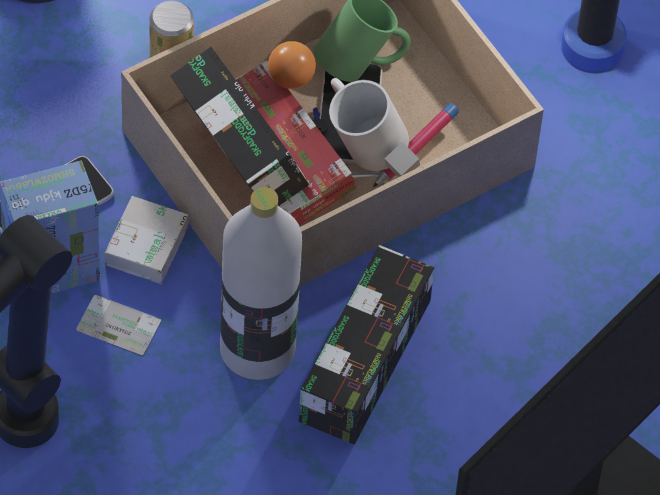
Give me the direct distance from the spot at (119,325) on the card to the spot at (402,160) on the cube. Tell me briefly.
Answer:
That's roughly 39 centimetres.
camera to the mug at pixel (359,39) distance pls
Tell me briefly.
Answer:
It's 444 centimetres away.
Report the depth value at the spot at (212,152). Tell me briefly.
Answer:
Approximately 446 centimetres.
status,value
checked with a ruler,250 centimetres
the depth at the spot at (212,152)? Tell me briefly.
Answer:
250 centimetres from the camera.
